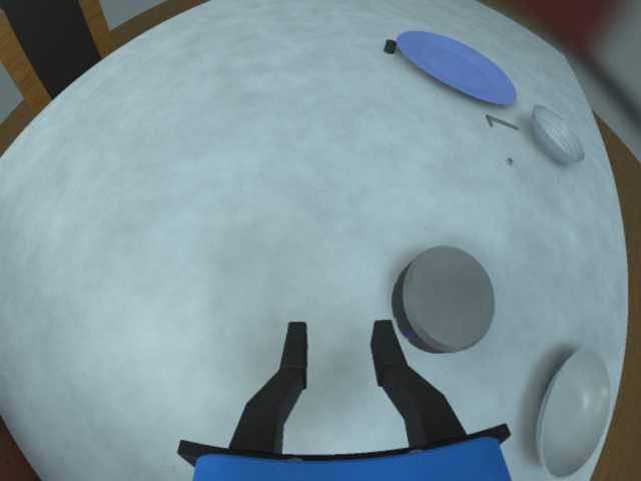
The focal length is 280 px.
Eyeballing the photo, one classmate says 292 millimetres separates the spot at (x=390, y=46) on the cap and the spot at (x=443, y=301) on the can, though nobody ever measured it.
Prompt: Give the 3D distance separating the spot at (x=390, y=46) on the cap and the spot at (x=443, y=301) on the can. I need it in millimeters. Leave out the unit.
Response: 420

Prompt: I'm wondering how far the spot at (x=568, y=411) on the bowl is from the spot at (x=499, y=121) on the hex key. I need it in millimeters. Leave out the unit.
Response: 408

